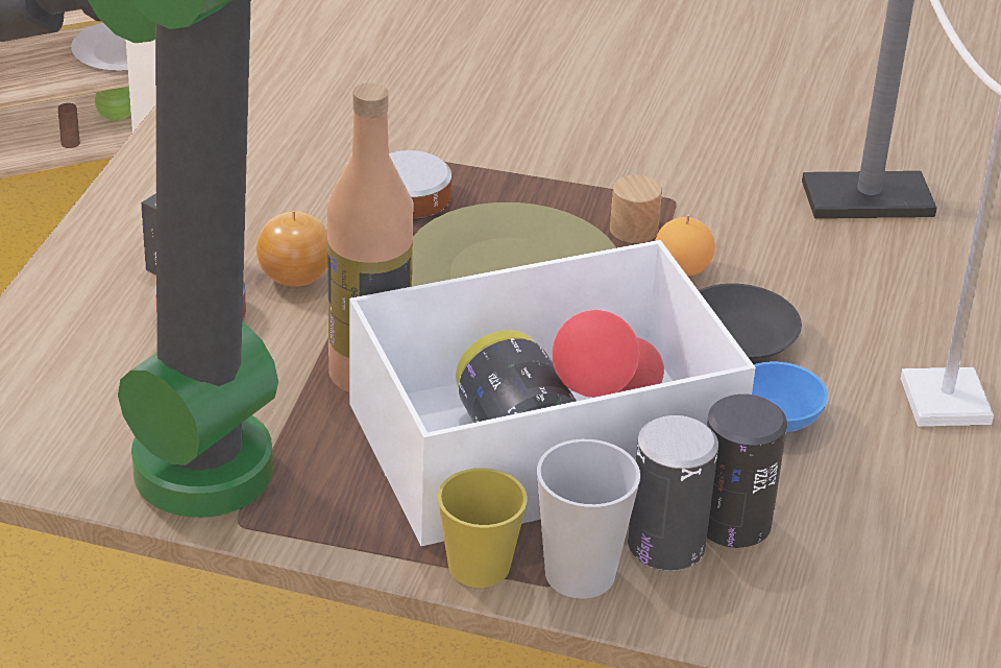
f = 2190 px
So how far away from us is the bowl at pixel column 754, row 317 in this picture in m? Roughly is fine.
about 2.1 m
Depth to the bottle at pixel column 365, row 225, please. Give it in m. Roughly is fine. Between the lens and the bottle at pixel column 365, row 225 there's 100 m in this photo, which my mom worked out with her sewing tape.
100 m can't be right. It looks like about 1.9 m.
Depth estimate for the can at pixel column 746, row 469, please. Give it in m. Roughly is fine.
about 1.8 m
